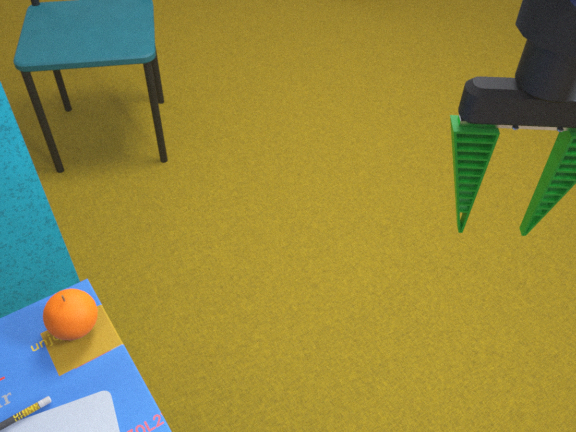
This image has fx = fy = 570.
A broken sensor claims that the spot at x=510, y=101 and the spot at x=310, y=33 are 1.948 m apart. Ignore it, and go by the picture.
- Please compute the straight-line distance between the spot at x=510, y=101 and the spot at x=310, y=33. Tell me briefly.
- About 2.577 m.
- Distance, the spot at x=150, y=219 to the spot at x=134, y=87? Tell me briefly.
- Close to 0.812 m.
